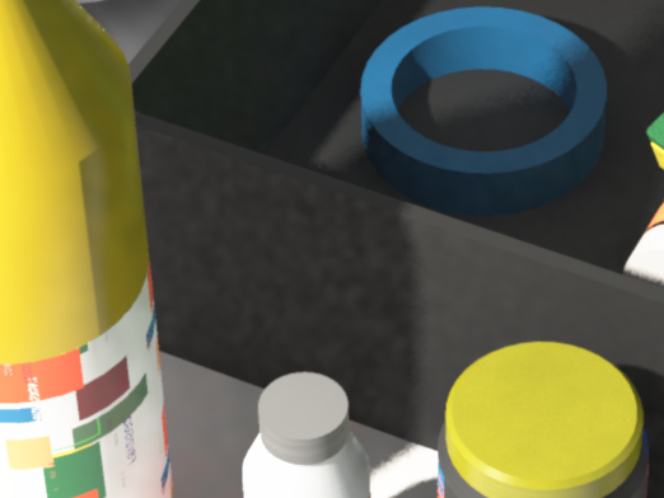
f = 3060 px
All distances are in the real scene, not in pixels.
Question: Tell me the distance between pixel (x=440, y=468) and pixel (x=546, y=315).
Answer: roughly 7.9 cm

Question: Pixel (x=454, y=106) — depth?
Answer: roughly 127.8 cm

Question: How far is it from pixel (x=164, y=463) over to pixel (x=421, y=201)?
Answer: roughly 21.6 cm

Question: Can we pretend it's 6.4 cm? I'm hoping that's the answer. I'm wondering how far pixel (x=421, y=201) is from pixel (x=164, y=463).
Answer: roughly 21.6 cm

